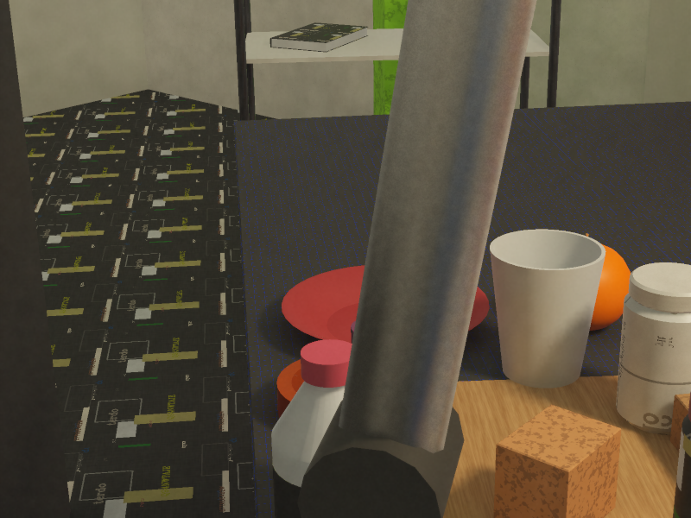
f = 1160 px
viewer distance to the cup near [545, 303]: 862 millimeters
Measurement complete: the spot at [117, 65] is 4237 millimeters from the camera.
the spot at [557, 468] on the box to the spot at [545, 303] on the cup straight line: 188 millimeters
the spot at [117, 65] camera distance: 4237 millimeters
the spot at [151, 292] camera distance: 2547 millimeters
